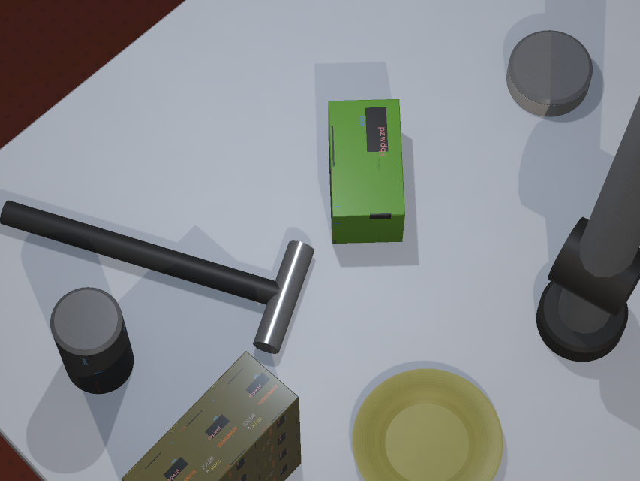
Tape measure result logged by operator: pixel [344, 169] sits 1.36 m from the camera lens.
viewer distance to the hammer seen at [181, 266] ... 1.37 m
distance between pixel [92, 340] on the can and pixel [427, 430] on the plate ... 0.24 m
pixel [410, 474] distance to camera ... 1.32 m
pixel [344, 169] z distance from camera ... 1.36 m
